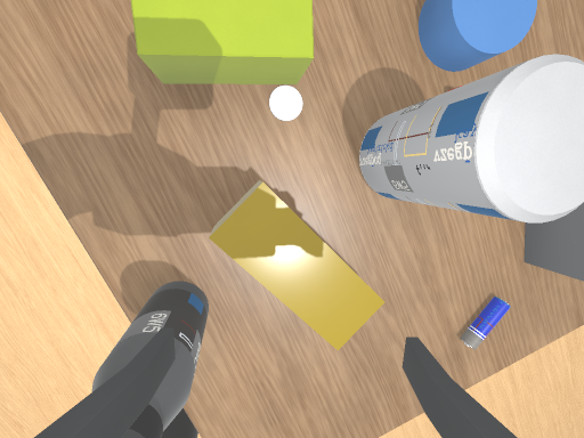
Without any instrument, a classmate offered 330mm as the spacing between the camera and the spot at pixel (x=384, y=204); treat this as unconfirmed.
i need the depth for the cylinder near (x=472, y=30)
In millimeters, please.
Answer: 190
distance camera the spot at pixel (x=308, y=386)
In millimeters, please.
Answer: 252
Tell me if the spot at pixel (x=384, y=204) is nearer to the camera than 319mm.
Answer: Yep.
